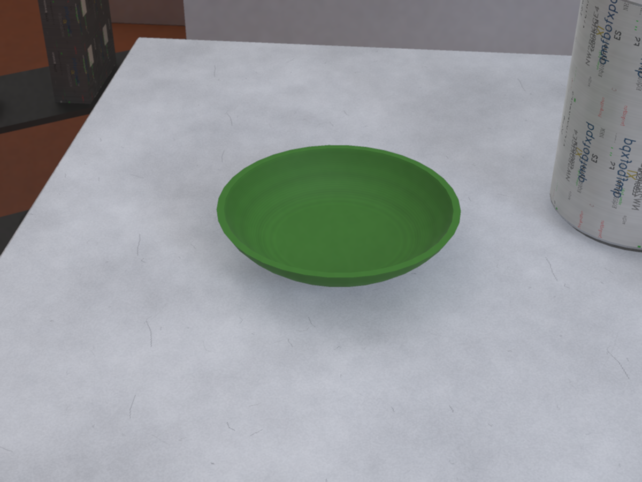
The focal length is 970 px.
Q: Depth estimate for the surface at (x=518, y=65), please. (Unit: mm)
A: About 557 mm from the camera.
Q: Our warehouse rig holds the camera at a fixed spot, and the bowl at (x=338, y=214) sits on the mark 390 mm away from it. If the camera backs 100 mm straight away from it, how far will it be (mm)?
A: Going by the figure you gave, it's 490 mm.
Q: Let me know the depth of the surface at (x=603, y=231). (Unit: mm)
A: 373 mm.
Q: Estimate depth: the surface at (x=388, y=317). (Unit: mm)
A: The camera is 343 mm from the surface at (x=388, y=317).
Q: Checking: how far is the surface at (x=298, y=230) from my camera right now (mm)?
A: The camera is 381 mm from the surface at (x=298, y=230).
